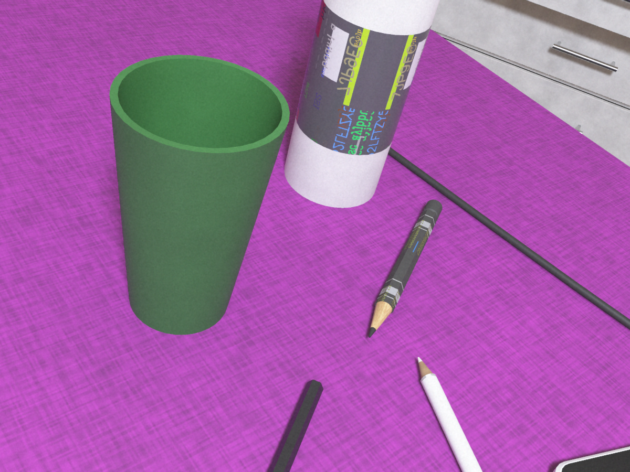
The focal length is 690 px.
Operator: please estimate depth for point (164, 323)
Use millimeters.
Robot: 320 mm
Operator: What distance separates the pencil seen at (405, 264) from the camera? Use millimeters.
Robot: 382 mm
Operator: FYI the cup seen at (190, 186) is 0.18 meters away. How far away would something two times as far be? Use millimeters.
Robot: 360 mm
